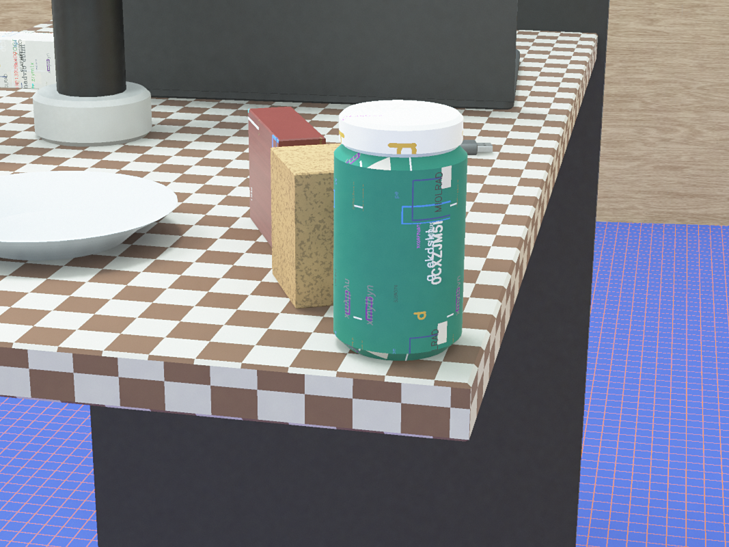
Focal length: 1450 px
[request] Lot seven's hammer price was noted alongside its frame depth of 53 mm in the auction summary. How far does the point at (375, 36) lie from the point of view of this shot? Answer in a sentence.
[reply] The point at (375, 36) sits 1216 mm from the camera.
